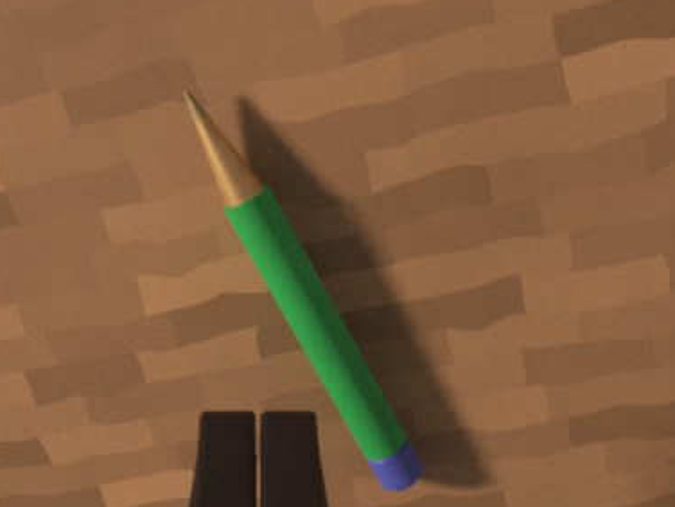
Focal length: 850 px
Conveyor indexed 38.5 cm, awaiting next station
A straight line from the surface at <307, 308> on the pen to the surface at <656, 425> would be 7.6 cm long.
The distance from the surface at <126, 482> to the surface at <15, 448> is 2.7 cm.
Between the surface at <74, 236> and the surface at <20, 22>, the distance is 4.3 cm.
